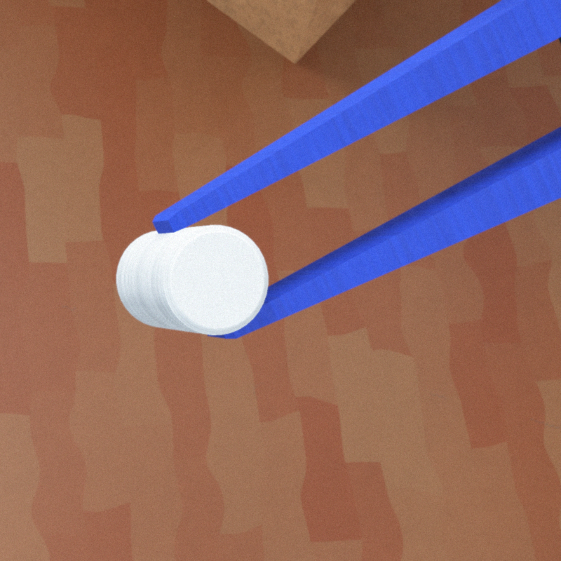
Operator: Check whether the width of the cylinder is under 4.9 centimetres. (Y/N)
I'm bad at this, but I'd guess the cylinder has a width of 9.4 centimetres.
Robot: Y
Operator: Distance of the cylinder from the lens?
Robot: 27 centimetres
